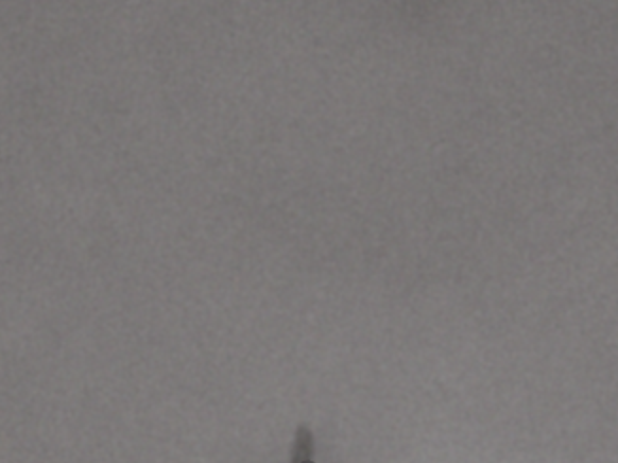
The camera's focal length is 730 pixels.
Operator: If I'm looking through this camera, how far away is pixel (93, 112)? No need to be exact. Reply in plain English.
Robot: It's roughly 0.18 m from the lens.
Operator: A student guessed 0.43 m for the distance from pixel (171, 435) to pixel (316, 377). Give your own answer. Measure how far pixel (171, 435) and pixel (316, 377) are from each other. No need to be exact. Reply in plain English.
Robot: They're about 0.05 m apart.
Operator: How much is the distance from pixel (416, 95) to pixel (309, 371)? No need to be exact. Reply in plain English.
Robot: It's about 0.08 m.
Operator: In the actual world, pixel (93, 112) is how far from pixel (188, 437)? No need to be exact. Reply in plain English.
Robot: That's roughly 0.09 m.
